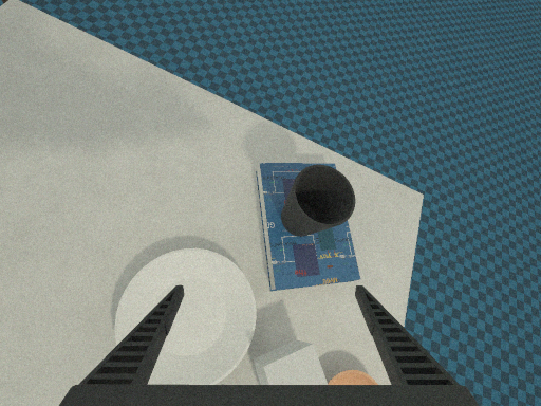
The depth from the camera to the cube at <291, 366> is 30.9 cm.
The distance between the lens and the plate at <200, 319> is 35.4 cm.
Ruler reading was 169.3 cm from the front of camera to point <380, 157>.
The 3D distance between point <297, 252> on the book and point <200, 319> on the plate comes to 14.4 cm.
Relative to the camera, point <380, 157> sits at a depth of 169.3 cm.
